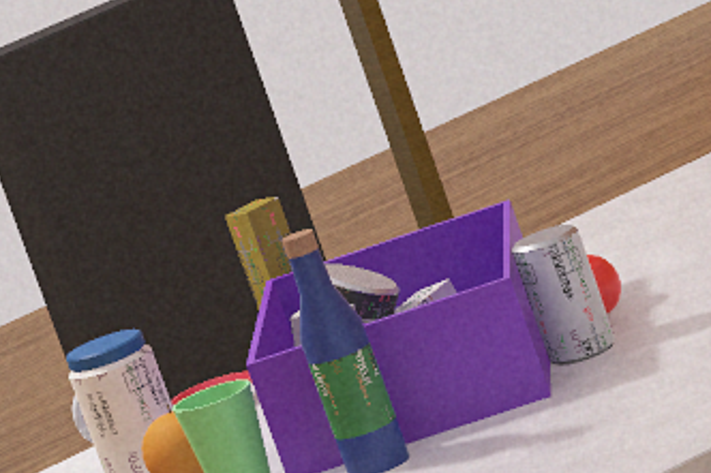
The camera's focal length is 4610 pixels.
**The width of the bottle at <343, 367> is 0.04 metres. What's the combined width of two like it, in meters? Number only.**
0.08

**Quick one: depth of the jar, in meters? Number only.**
3.29

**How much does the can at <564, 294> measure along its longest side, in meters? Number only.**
0.09

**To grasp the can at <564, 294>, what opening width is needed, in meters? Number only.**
0.05

